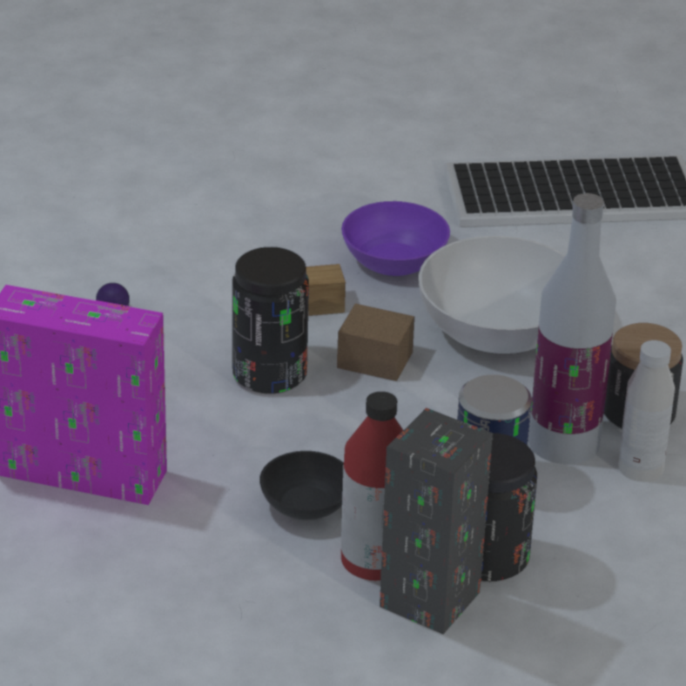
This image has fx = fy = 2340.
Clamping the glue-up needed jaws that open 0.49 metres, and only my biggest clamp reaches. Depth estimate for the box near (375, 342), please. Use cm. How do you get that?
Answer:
True size ≈ 8.7 cm
Opposite edges: (338, 333), (413, 350)
Apparent size = √((413 − 338)² + (350 − 333)²) = 77 px
Depth = focal length × true size ÷ apparent size = 2340 × 8.7 ÷ 77 = 264.4 cm
